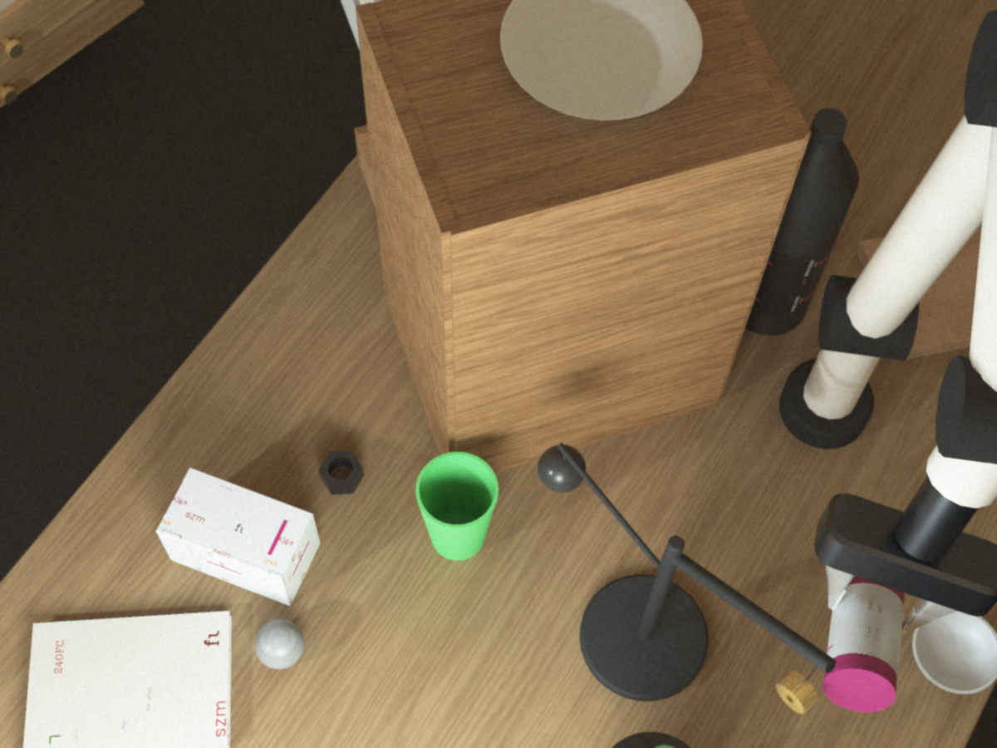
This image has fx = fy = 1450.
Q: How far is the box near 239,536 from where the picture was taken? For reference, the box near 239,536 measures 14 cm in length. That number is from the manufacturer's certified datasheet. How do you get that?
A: Actual size ≈ 14.0 cm (as stated)
Endpoints: (168, 508), (310, 563)
Size in pixels = √((310 - 168)² + (563 - 508)²) = 152 px
Distance = focal length × actual size / size in pixels = 1450 × 14.0 / 152 = 133.6 cm
